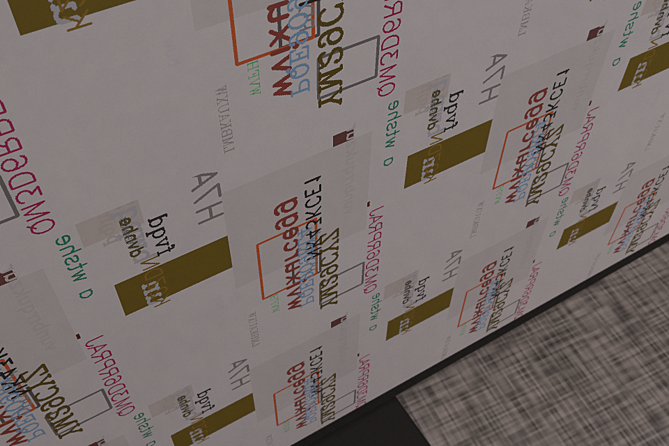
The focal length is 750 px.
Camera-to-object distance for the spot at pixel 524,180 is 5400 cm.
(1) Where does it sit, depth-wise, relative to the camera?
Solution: 5400 cm can't be right. It looks like about 26.3 cm.
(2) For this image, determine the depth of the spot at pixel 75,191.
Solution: 15.8 cm
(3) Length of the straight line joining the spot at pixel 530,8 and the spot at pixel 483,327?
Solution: 17.6 cm
